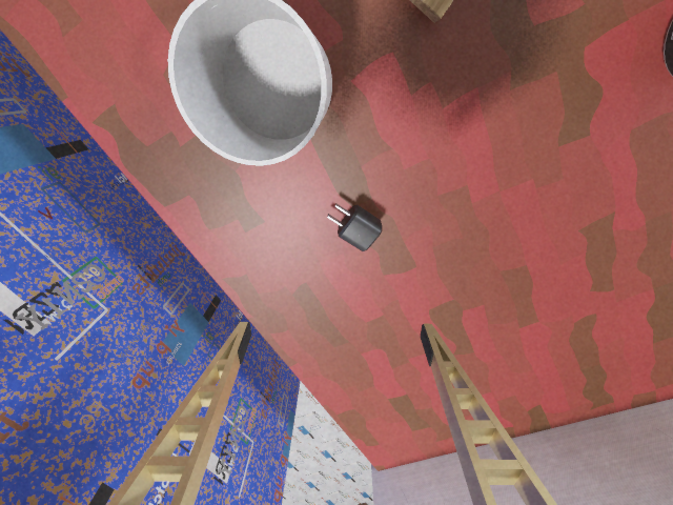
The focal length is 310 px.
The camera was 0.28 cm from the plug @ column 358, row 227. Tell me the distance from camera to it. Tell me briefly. 0.28 cm can't be right. It looks like about 0.28 m.
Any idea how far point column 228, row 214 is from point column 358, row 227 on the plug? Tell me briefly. Somewhere around 0.129 m.
